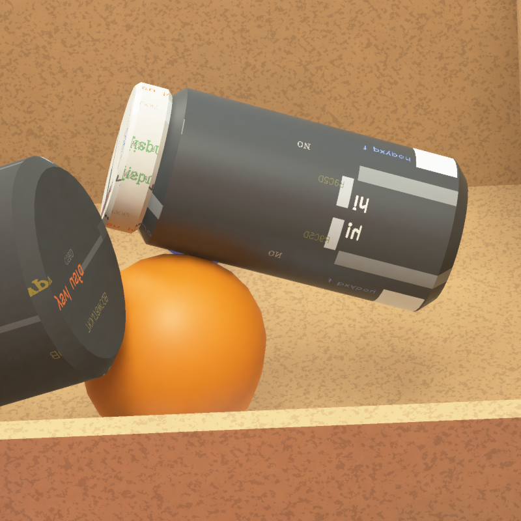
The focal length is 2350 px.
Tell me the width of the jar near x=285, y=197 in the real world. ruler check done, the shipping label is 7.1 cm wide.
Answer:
6.4 cm
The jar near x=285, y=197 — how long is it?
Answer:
14.4 cm
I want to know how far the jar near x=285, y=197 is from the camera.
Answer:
93 cm
